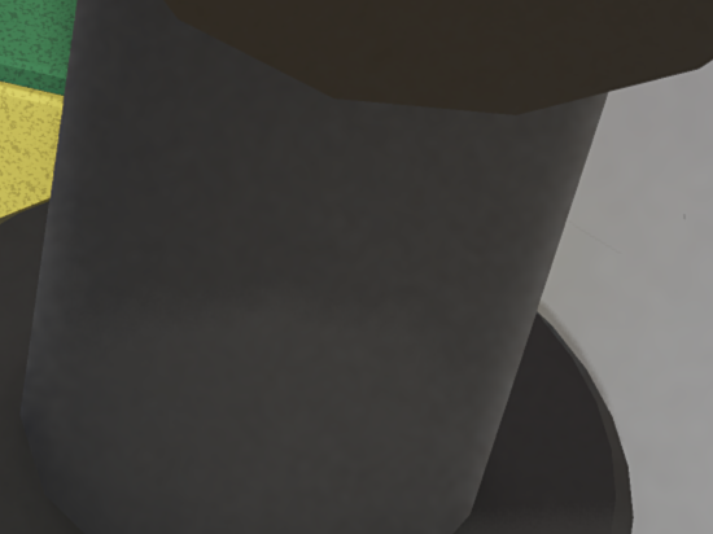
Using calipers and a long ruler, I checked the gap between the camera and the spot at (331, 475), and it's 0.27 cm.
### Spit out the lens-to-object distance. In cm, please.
That 0.27 cm doesn't fit this picture. I'd estimate 37.3 cm.

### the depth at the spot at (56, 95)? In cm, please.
47.1 cm.

